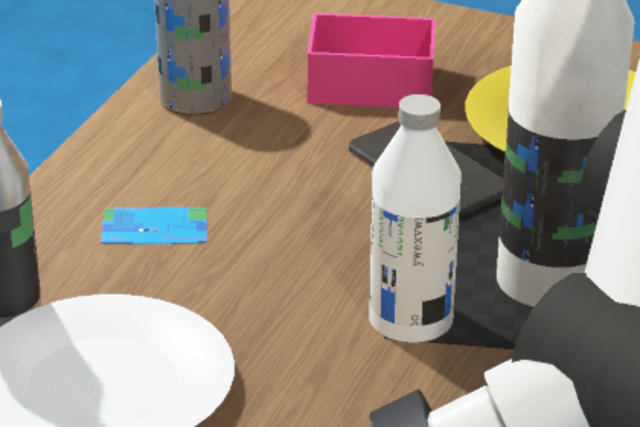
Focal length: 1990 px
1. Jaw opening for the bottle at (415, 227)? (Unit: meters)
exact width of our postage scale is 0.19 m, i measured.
About 0.06 m.
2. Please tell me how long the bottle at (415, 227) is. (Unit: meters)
About 0.2 m.
